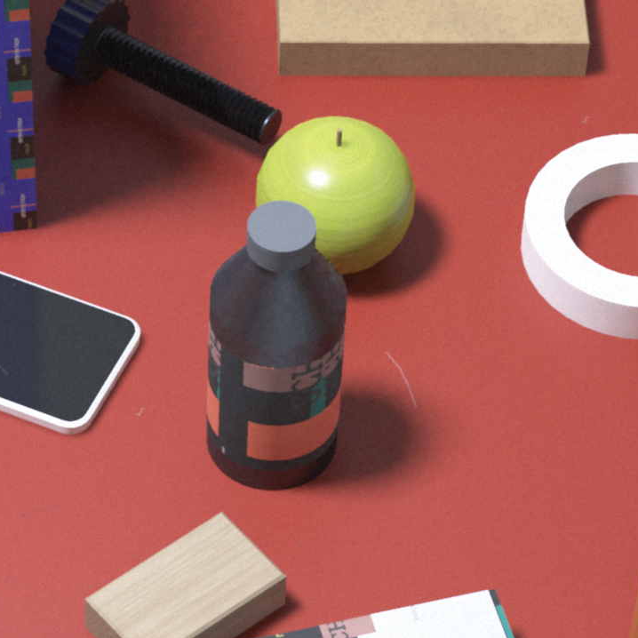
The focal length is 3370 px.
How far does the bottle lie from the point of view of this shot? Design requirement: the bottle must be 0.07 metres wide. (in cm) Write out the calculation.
Real size ~ 6.0 cm
Edges: (209, 343), (343, 348)
Size in pixels = sqrt((343 - 209)**2 + (348 - 343)**2) = 134 px
Distance from the camera = focal length * real size / size in pixels = 3370 * 6.0 / 134 = 150.9 cm
